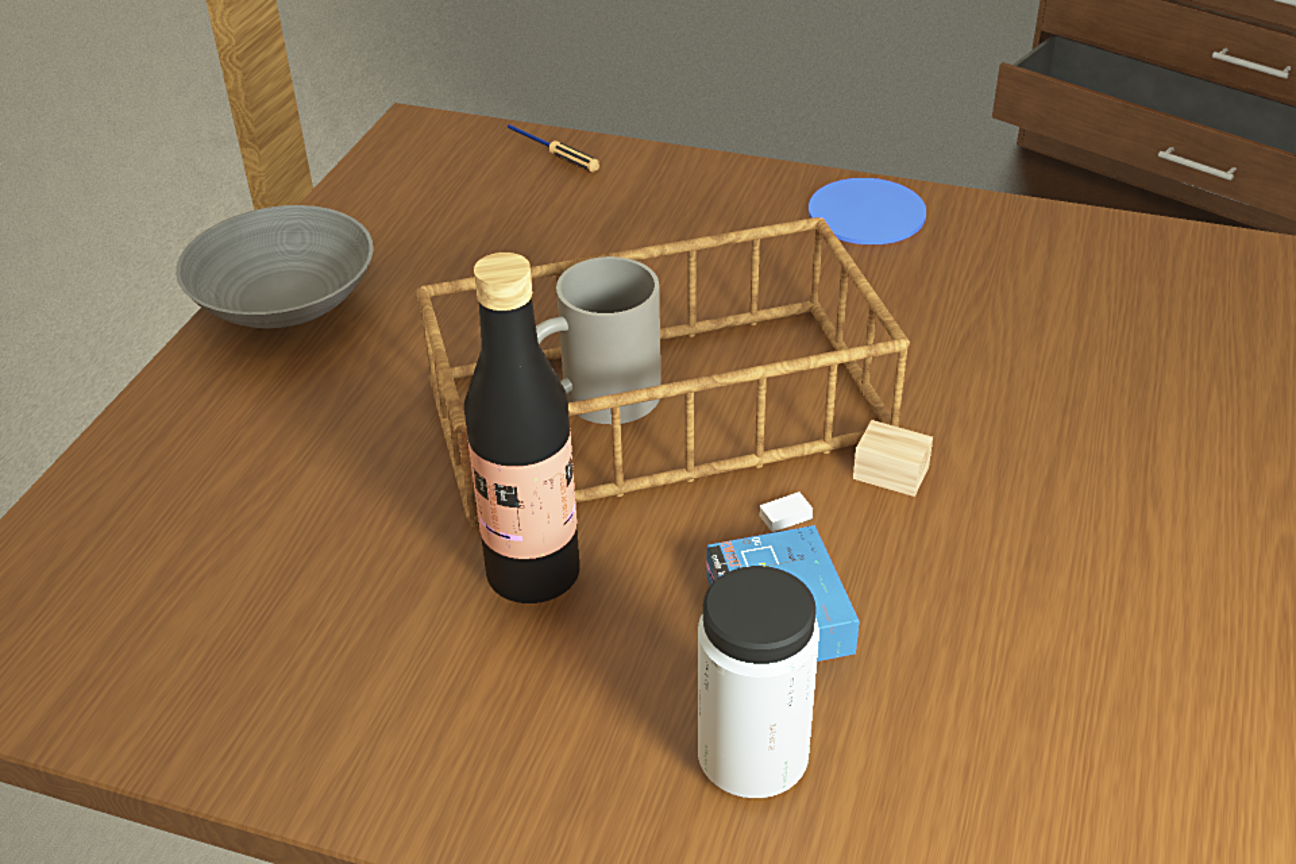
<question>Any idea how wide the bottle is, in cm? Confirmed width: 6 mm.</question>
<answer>6 mm can't be right. It looks like about 6 cm.</answer>
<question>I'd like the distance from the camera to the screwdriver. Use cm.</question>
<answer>Approx. 130 cm.</answer>
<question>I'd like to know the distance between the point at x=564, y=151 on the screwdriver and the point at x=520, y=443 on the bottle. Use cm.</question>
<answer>Approx. 55 cm.</answer>
